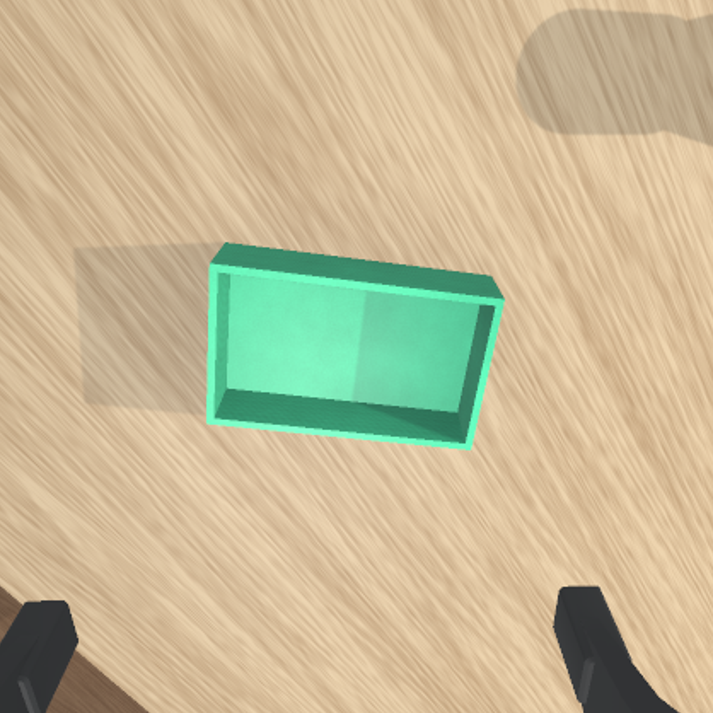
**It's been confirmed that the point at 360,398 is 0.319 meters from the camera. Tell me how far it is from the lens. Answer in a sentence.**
The depth is 0.319 meters.

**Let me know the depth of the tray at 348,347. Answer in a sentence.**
That's 0.308 meters.

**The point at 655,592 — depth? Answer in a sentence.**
That's 0.375 meters.

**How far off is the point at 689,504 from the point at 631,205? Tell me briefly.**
0.173 meters

